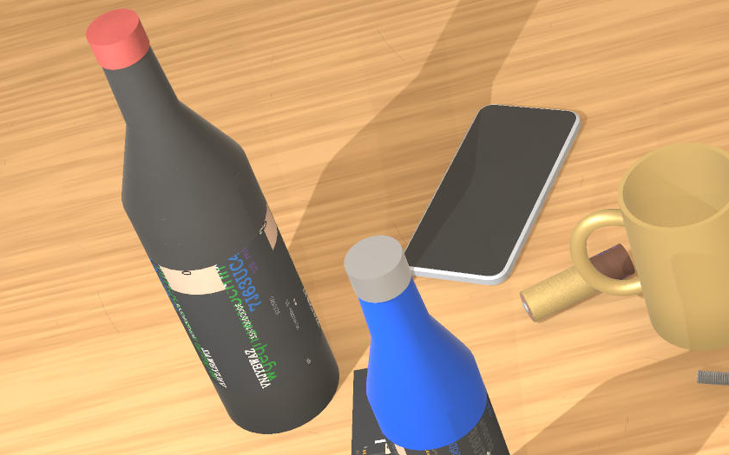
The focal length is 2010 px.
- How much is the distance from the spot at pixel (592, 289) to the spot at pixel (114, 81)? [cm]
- about 34cm
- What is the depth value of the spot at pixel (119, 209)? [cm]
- about 143.8cm
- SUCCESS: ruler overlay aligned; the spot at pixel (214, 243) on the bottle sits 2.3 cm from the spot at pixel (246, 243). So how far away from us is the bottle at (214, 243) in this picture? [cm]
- about 123.7cm
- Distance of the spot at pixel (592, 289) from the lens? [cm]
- about 135.6cm
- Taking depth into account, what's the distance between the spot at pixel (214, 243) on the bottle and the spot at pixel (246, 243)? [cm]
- 2.3cm
